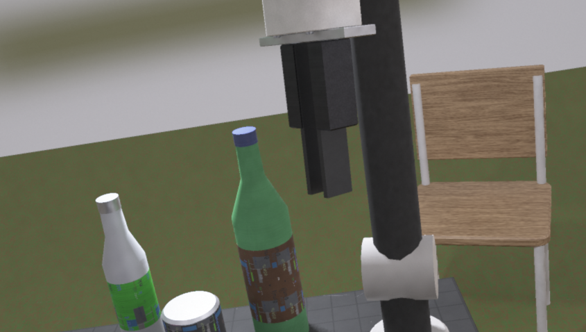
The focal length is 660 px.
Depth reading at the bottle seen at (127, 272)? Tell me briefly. Close to 0.902m.
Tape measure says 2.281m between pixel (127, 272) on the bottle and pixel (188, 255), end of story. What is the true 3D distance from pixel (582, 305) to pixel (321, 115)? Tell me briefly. Straight line: 2.187m.
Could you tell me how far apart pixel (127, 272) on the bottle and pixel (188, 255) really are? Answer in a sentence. No need to estimate: it's 2.281m.
